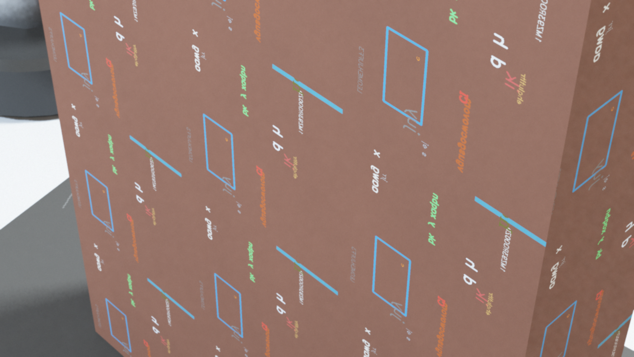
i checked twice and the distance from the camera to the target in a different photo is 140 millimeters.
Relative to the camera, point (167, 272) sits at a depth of 448 millimeters.
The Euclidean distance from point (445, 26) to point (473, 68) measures 11 millimeters.
